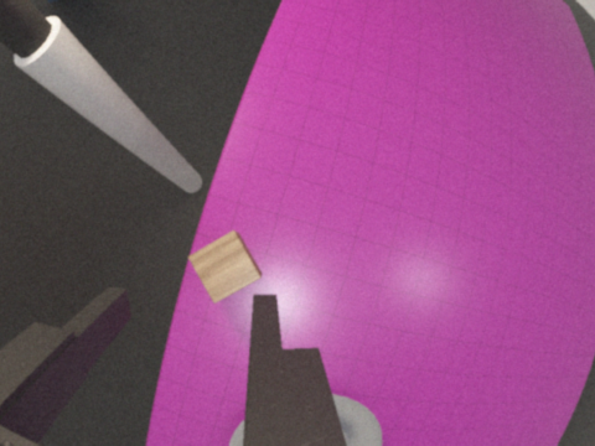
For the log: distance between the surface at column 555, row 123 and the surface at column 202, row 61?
Approx. 141.3 cm

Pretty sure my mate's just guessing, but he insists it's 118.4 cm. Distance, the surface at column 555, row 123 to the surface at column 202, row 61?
Approx. 141.3 cm

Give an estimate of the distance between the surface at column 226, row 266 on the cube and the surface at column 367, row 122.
Approx. 19 cm

